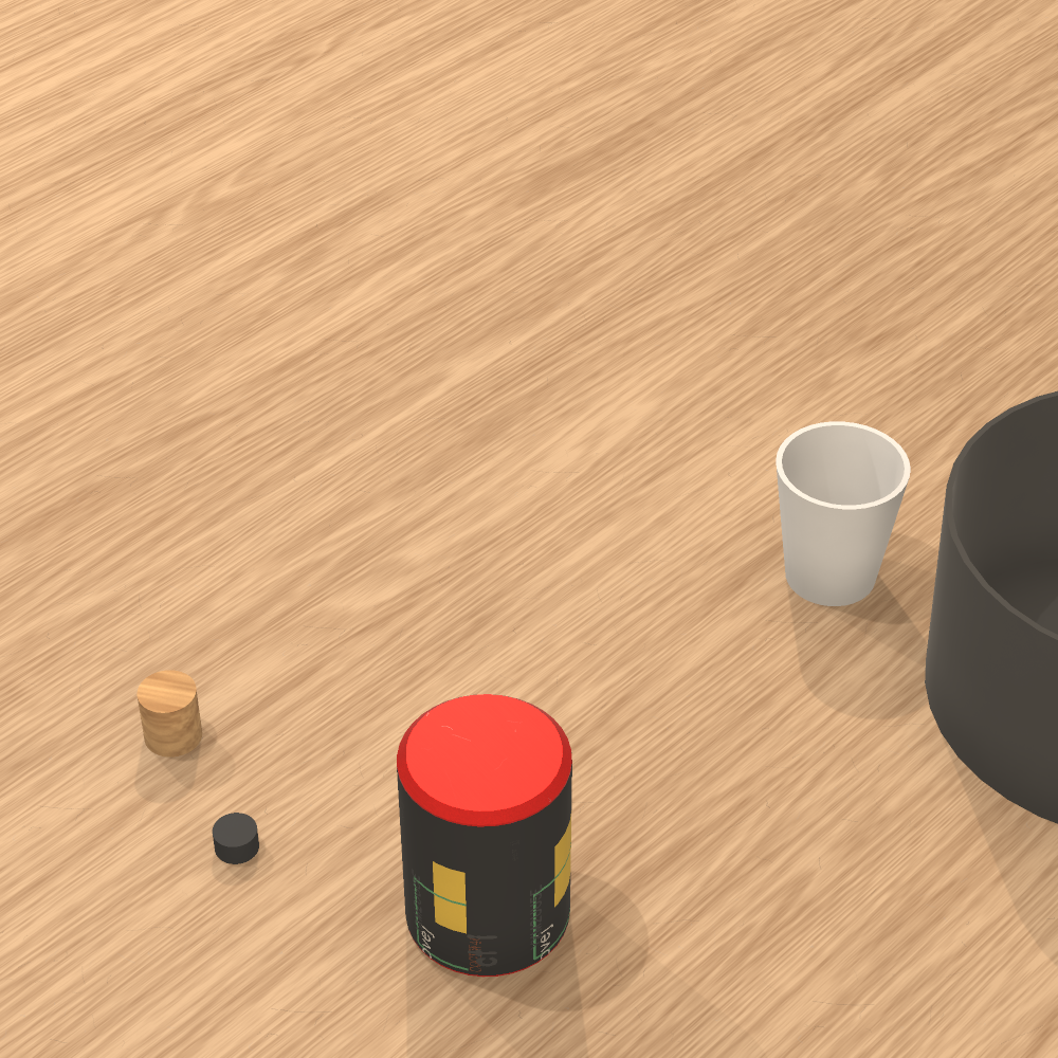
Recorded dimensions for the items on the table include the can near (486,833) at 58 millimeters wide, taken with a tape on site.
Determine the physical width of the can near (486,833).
58 millimeters

